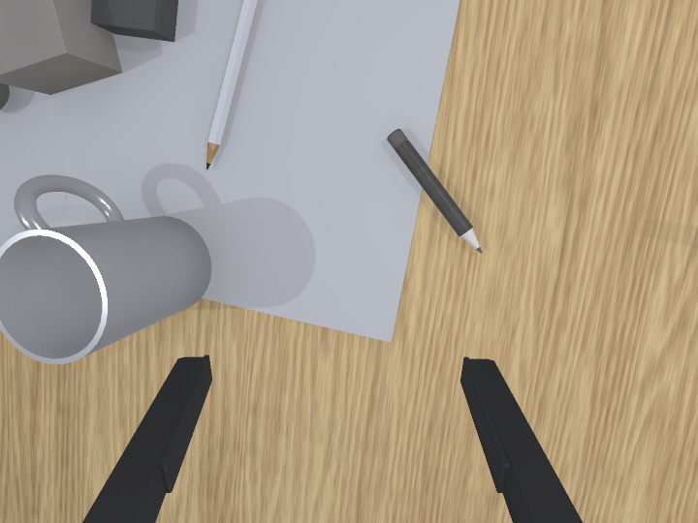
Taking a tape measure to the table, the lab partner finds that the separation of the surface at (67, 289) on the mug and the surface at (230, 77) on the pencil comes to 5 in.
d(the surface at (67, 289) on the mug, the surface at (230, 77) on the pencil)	5 in
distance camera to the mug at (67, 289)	9 in
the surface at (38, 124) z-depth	11 in
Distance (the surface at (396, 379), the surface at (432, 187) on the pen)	4 in
